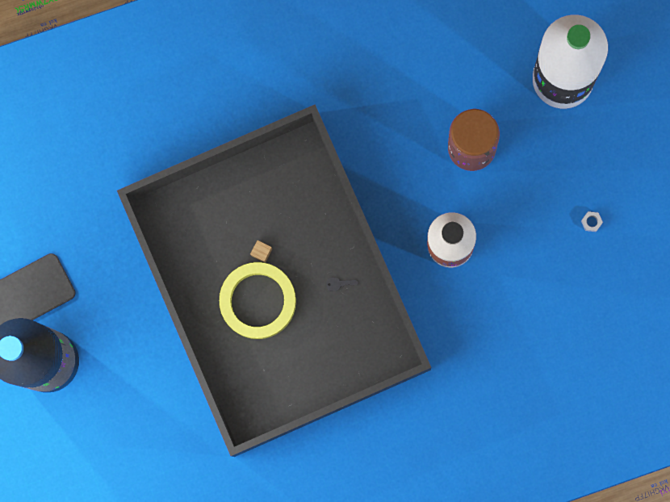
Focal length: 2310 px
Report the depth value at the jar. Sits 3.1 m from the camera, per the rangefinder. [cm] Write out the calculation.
Depth = 310.0 cm (as stated)
No estimate is needed, so the answer is 310.0 cm.
